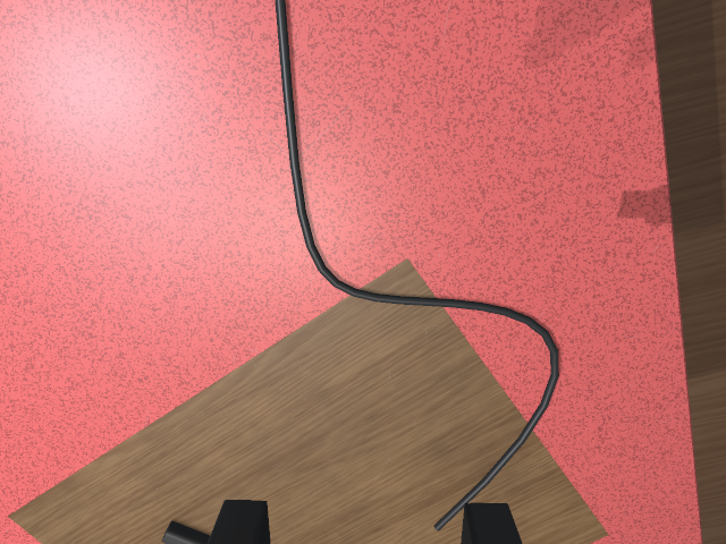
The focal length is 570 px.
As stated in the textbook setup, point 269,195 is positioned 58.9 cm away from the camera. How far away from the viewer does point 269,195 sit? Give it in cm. 58.9 cm
